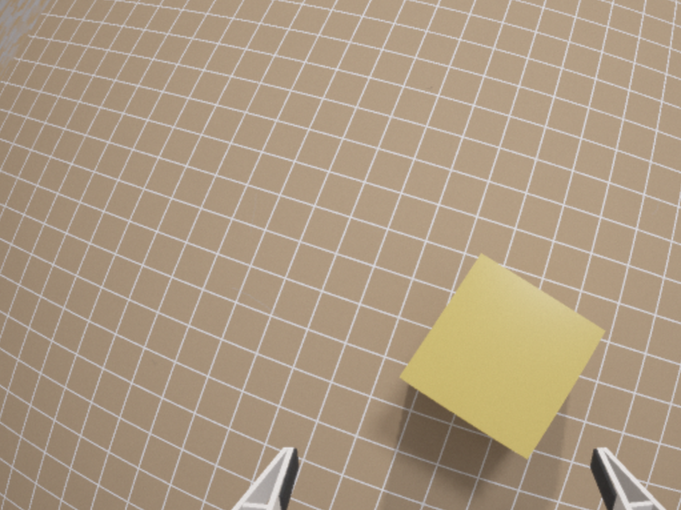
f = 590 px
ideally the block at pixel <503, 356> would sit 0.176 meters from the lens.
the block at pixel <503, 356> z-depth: 0.202 meters.
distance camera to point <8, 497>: 0.278 meters.
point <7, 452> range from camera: 0.285 meters.
